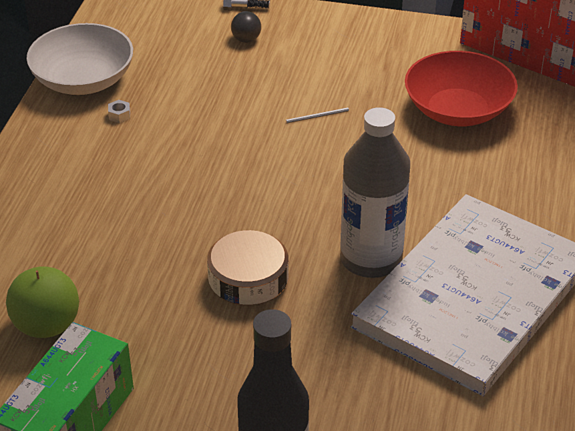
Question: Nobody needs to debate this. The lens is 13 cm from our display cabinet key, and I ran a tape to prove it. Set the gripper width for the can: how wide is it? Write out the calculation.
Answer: Distance from the camera ≈ 136.2 cm
Edges: (208, 267), (288, 267)
Span in the image = 288 − 208 = 80 px
Focal length ≈ 1320 px
True span = distance from the camera × span in the image ÷ focal length = 136.2 × 80 ÷ 1320 = 8.3 cm
